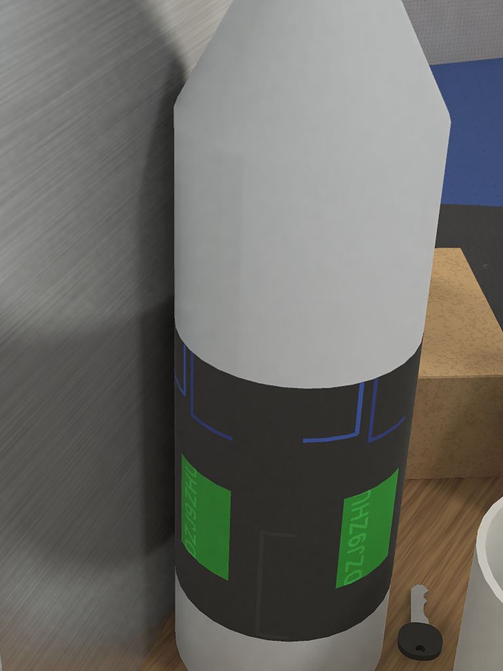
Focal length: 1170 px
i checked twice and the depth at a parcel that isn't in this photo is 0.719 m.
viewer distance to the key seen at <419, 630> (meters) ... 0.495
